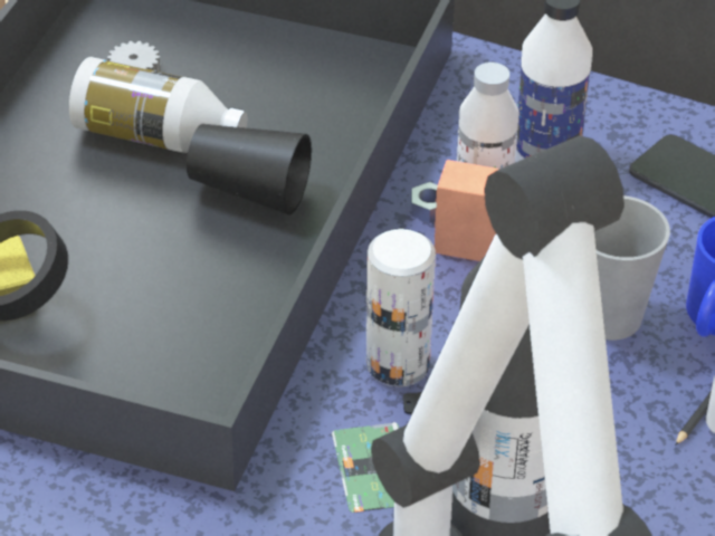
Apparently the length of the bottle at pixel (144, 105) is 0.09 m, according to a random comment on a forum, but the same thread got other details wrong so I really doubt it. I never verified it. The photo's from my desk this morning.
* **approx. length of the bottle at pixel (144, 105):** 0.16 m
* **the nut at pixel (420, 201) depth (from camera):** 1.74 m
